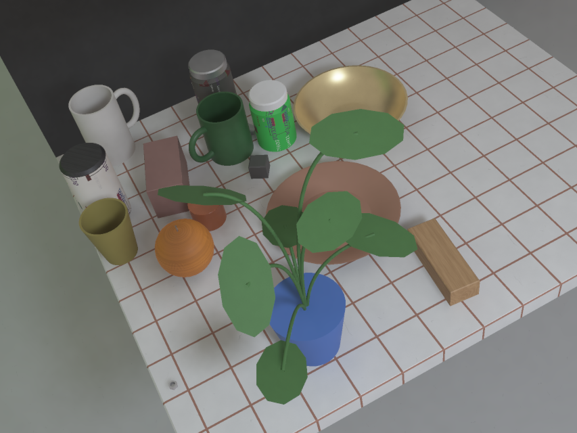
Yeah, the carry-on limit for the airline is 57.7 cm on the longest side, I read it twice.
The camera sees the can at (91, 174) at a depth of 98.7 cm.
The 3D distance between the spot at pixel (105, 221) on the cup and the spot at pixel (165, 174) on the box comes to 10.8 cm.
